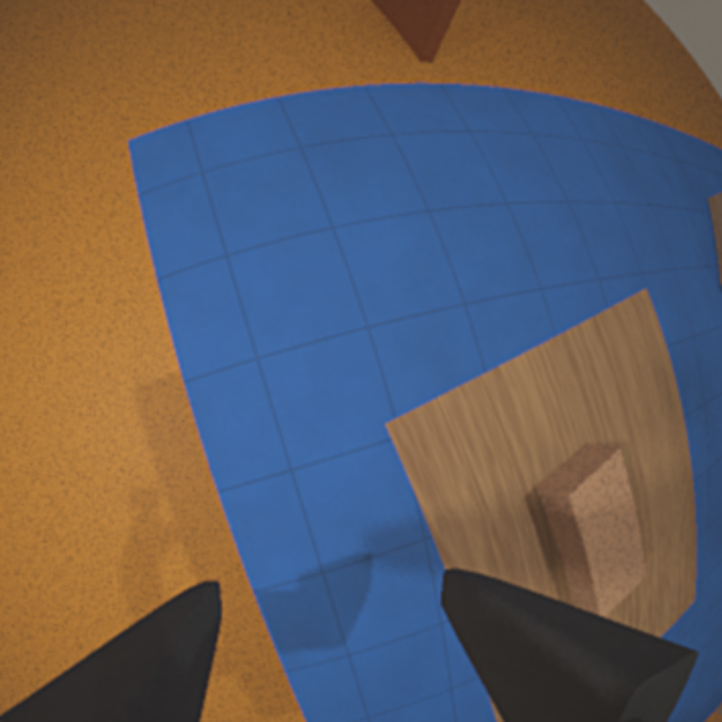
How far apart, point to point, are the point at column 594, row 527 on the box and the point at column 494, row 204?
About 19 cm.
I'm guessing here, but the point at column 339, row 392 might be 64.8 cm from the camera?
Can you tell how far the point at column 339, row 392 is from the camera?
About 18.8 cm.
